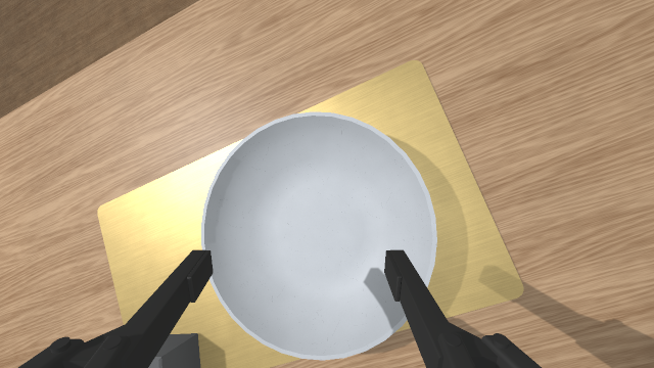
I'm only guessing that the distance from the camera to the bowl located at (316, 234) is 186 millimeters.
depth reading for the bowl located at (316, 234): 243 millimeters
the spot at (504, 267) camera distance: 212 millimeters
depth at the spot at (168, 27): 303 millimeters
